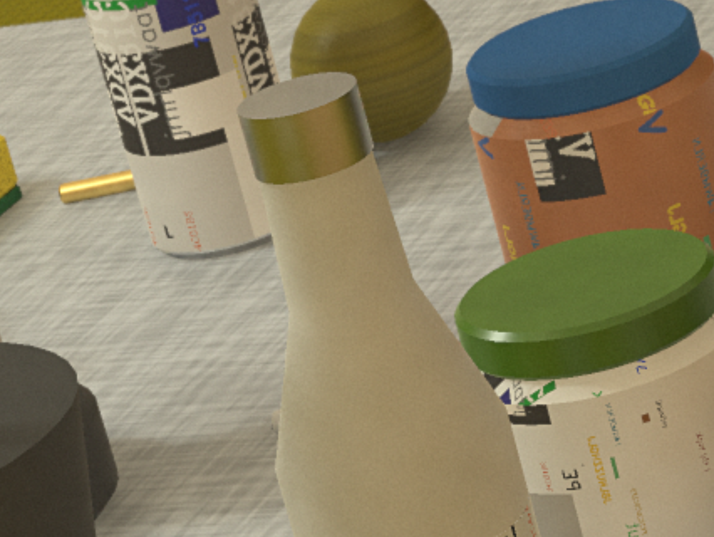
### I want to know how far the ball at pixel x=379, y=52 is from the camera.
173.4 centimeters

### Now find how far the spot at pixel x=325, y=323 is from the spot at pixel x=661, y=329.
18.3 centimeters

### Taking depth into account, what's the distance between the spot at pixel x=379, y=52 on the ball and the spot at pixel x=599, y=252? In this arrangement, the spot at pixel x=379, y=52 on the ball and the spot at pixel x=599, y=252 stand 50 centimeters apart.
50 centimeters

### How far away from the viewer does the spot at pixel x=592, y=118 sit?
148.7 centimeters

